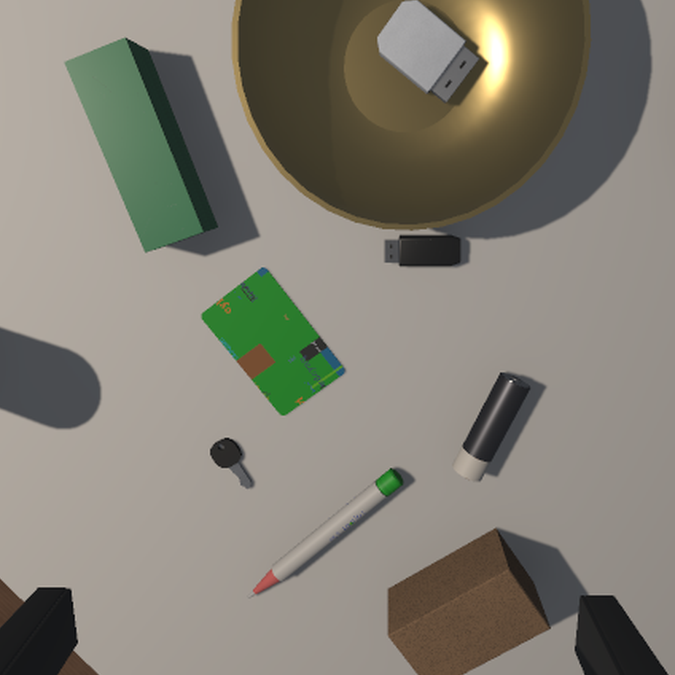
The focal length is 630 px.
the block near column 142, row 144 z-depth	353 mm
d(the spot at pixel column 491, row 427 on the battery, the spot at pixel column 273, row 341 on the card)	149 mm
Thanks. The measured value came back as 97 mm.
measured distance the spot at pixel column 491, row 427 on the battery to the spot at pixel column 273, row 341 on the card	97 mm
